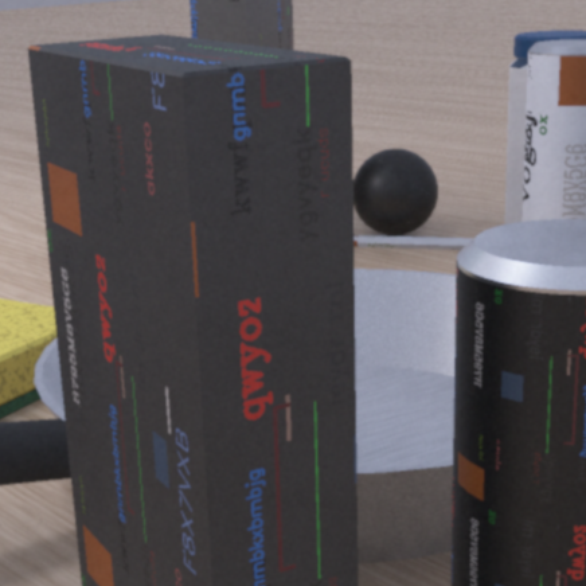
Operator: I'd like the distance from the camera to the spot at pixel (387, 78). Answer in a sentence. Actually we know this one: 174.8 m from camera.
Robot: Roughly 174.8cm. The 174.8 m figure must have the wrong number or unit.
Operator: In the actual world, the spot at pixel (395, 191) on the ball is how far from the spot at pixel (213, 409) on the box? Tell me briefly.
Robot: Around 58.7cm.
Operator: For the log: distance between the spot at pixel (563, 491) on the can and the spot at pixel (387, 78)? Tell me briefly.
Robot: Around 152.1cm.
